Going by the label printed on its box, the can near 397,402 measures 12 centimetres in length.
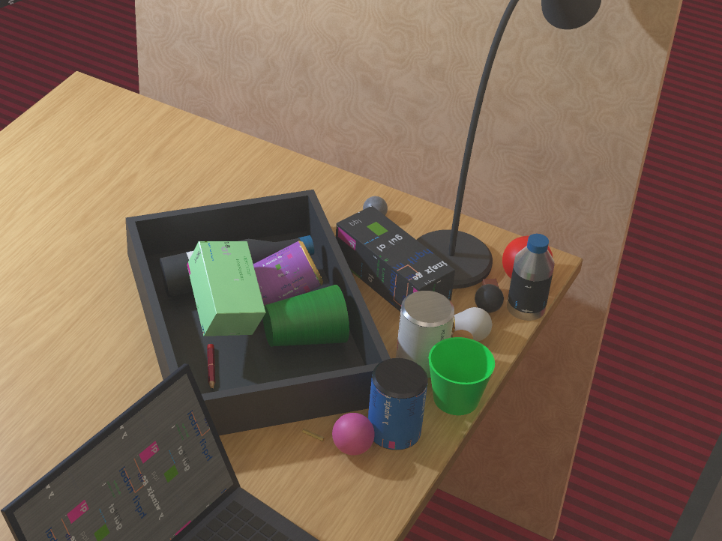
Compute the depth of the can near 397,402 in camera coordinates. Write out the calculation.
True span = 12.0 cm (from the question)
Opposite edges: (392, 448), (402, 358)
Apparent span = sqrt((402 - 392)**2 + (448 - 358)**2) = 91 px
Focal length ~ 1440 px
Distance from the camera = focal length * true span / apparent span = 1440 * 12.0 / 91 = 189.9 cm
